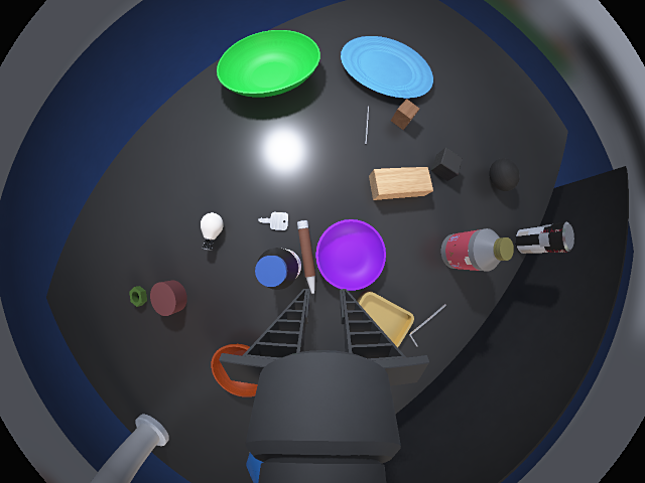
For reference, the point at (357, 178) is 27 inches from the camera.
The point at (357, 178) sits 27 inches from the camera.
